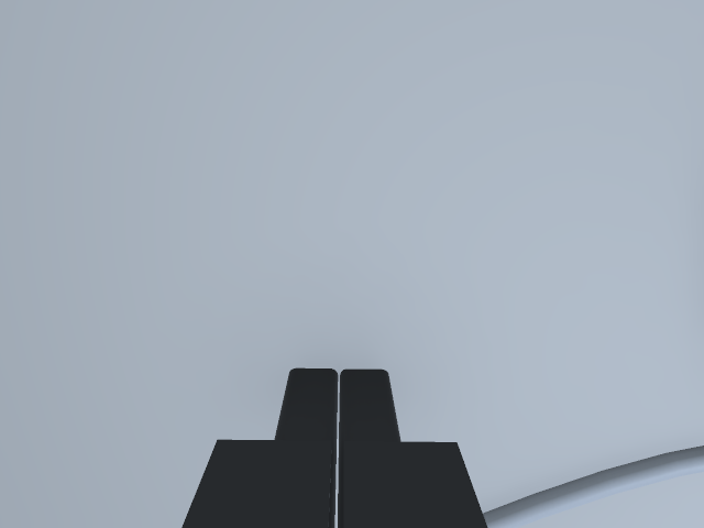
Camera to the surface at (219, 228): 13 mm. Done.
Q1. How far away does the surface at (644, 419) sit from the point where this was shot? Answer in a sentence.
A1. I'd estimate 15 centimeters.

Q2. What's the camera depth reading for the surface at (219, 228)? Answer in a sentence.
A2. Roughly 12.7 centimeters. The 13 mm figure must have the wrong number or unit.

